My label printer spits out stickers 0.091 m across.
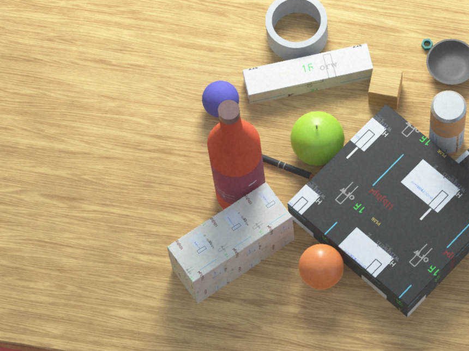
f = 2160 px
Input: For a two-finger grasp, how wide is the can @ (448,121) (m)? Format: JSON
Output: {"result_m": 0.05}
